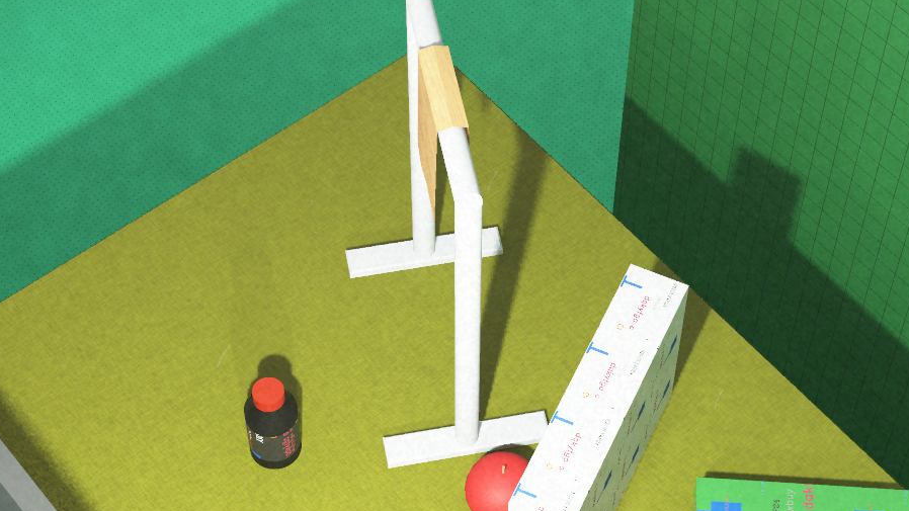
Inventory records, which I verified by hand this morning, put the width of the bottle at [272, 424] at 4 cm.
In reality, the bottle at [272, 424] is 4 cm wide.
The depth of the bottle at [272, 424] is 159 cm.
